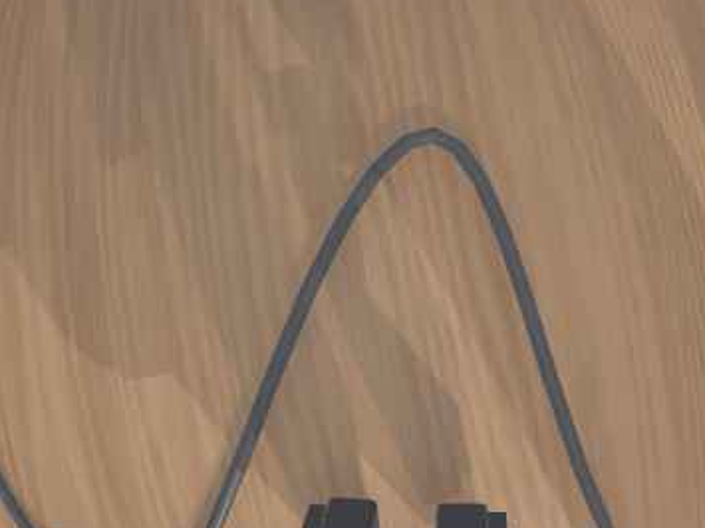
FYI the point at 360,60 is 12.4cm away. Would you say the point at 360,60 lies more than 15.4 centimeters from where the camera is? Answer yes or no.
No
